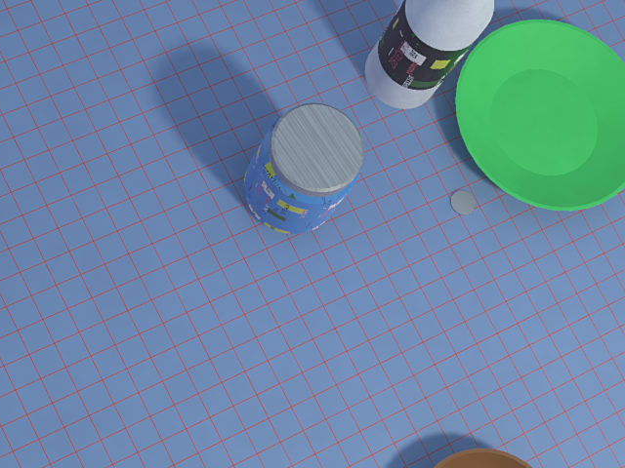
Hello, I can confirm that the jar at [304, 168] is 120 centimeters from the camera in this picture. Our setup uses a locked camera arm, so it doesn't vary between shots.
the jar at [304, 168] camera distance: 120 centimeters.
